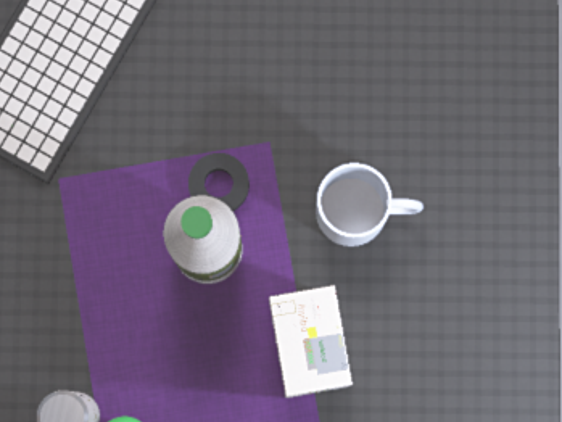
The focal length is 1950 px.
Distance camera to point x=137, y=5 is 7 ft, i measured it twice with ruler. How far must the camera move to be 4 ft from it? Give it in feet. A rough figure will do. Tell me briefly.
That comes to 3 ft.
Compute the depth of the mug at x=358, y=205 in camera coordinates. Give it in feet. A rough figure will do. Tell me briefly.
The distance between the lens and the mug at x=358, y=205 is 7 ft.
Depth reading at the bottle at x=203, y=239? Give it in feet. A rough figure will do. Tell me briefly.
Relative to the camera, the bottle at x=203, y=239 sits at a depth of 6 ft.
